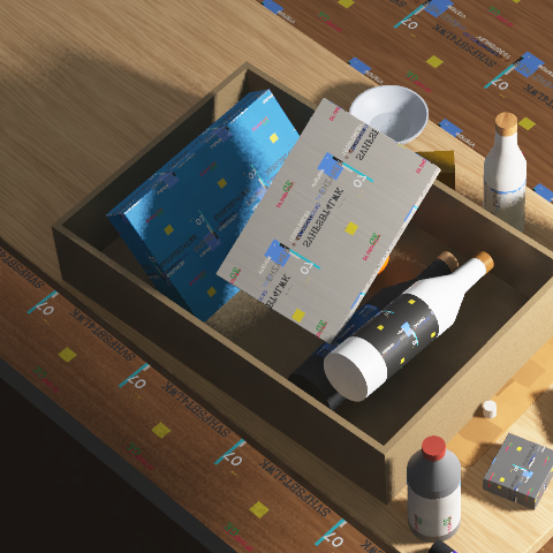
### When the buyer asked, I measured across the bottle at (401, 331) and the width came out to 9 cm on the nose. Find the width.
9 cm

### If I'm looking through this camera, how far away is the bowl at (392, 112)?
about 442 cm

